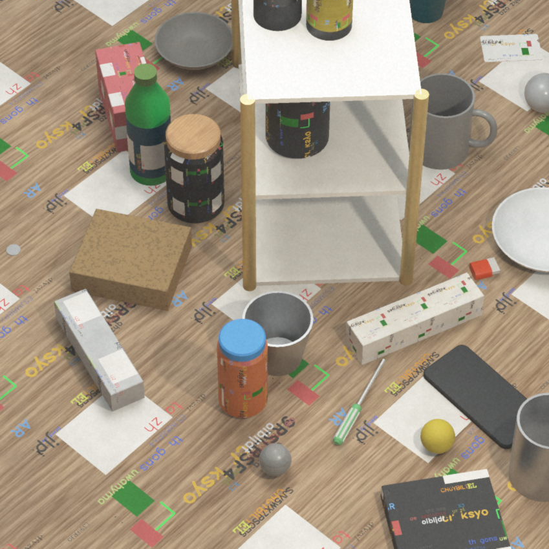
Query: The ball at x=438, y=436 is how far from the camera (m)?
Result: about 2.44 m
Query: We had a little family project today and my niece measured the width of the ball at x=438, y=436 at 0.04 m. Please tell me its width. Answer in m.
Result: 0.04 m
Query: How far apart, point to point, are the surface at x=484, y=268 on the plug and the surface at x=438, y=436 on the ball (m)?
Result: about 0.28 m
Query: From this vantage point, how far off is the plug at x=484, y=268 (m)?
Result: about 2.52 m
